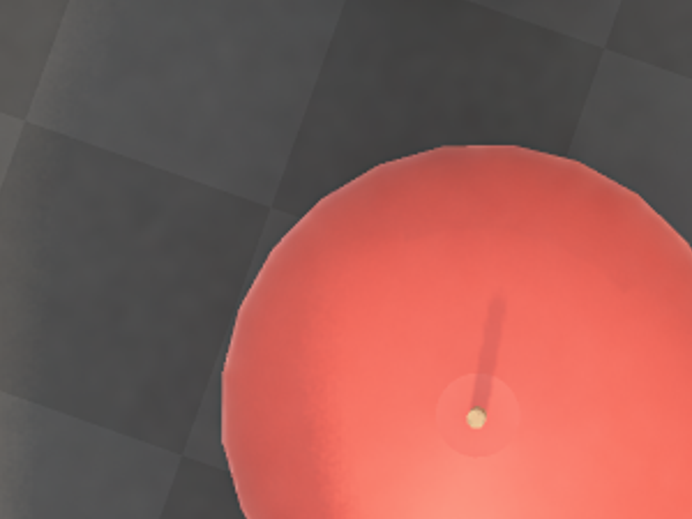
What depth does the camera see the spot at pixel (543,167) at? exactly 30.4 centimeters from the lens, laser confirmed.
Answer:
It's 30.4 centimeters.
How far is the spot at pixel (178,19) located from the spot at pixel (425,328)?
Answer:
10.7 centimeters
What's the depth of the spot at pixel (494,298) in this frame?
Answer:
The camera is 28.4 centimeters from the spot at pixel (494,298).
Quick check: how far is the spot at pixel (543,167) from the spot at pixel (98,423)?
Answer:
It comes to 10.7 centimeters.
